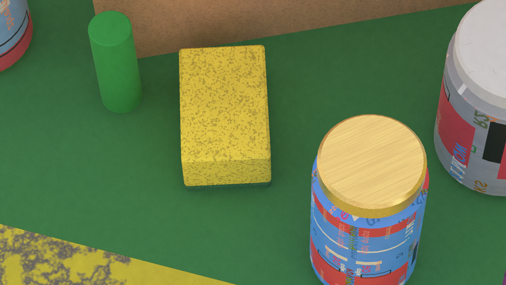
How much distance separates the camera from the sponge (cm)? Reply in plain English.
The depth of the sponge is 92.6 centimeters.

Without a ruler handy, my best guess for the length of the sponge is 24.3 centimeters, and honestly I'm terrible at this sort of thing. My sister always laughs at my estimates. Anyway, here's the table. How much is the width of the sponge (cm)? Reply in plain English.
The width of the sponge is 5.6 centimeters.

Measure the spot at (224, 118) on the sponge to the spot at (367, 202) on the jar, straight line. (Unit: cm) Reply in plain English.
Measured point to point, the spot at (224, 118) on the sponge and the spot at (367, 202) on the jar are 15.7 centimeters apart.

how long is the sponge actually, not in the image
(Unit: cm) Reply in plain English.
The longest visible dimension of the sponge is 9.4 centimeters.

